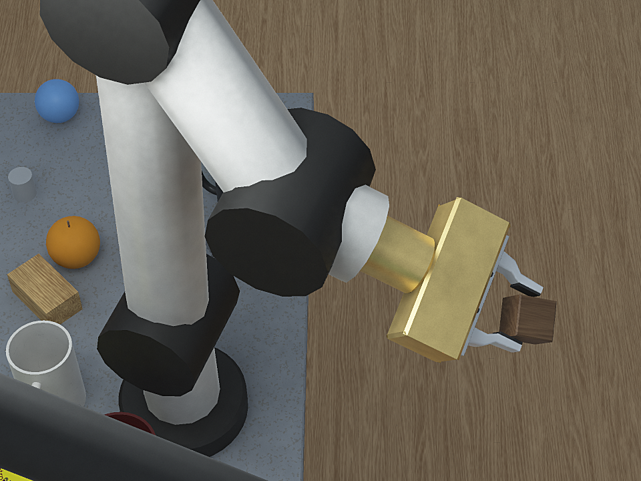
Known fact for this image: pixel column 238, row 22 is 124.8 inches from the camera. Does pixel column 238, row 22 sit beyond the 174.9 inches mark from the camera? No.
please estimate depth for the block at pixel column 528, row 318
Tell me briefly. Along the camera's viewing axis, the block at pixel column 528, row 318 is 48.5 inches out.
